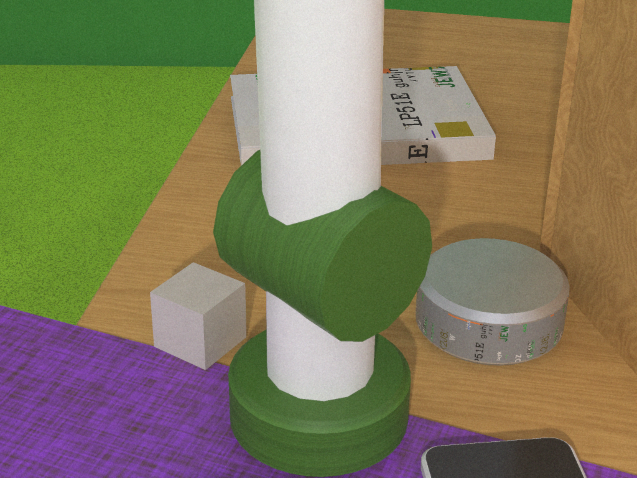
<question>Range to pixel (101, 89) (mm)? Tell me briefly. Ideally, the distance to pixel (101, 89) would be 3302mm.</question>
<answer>The distance between the lens and pixel (101, 89) is 2873mm.</answer>
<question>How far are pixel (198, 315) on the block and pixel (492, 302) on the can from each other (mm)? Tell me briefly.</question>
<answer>From pixel (198, 315) on the block to pixel (492, 302) on the can it is 159mm.</answer>
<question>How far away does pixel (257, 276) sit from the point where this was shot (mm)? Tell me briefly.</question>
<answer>Pixel (257, 276) has a depth from the camera of 539mm.</answer>
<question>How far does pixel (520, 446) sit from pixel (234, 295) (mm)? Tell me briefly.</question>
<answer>A straight line from pixel (234, 295) to pixel (520, 446) would be 173mm long.</answer>
